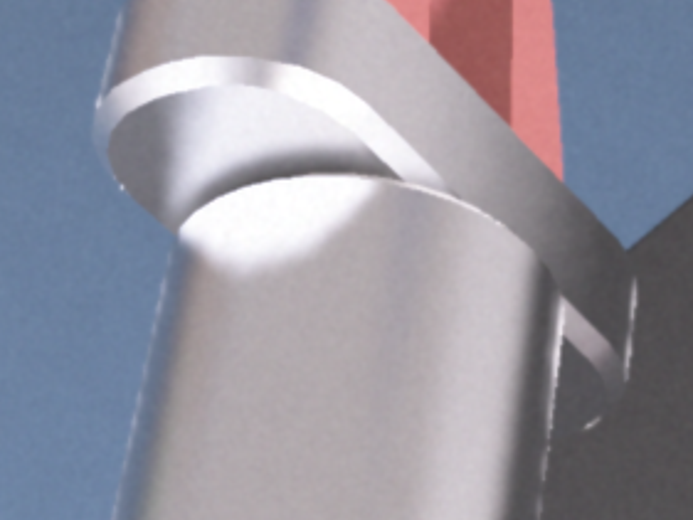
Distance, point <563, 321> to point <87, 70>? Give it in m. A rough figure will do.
1.35
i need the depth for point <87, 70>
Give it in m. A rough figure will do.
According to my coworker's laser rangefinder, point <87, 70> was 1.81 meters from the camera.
1.81
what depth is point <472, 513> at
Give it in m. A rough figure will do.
0.42
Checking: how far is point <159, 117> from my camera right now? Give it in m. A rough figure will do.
0.45
